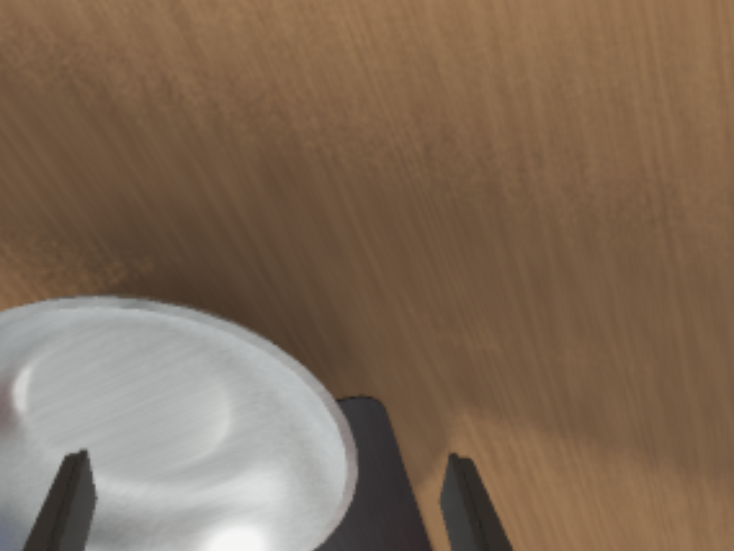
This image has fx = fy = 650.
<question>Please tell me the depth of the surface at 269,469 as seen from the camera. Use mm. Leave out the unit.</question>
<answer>209</answer>
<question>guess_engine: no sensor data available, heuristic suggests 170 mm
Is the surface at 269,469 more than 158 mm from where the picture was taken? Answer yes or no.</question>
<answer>yes</answer>
